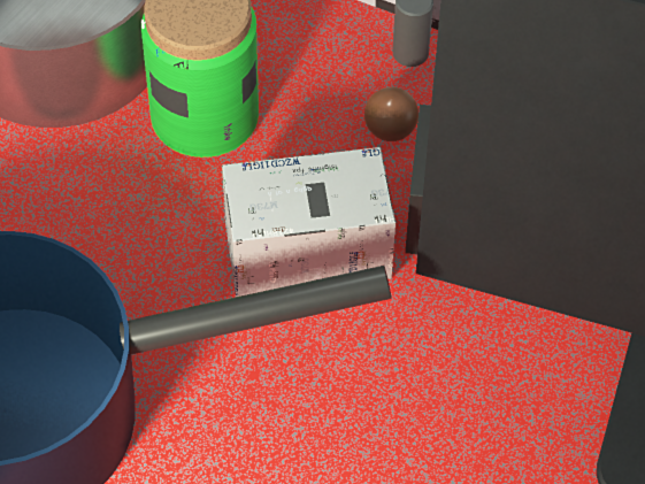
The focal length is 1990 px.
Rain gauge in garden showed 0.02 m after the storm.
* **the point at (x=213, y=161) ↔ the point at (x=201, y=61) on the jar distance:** 0.11 m
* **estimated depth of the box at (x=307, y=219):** 1.33 m
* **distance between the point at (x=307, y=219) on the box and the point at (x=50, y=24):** 0.3 m
